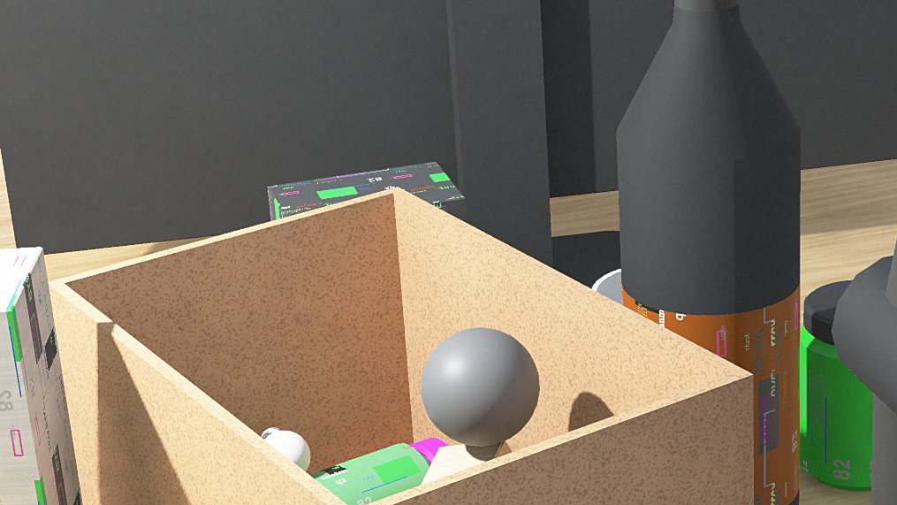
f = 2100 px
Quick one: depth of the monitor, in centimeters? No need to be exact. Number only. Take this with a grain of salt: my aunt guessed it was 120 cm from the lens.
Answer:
133
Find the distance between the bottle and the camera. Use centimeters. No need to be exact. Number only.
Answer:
98
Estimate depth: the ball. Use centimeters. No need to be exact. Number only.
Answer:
95
